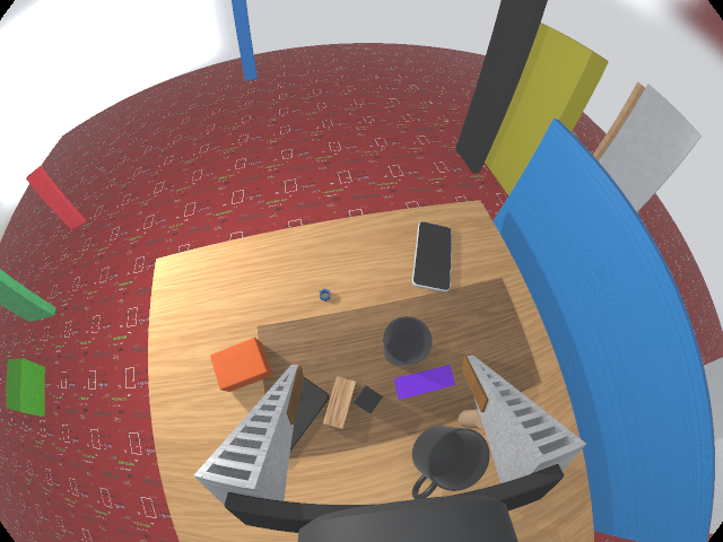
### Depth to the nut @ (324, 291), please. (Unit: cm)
49.4

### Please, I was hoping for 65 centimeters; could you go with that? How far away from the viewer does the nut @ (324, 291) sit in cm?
49.4

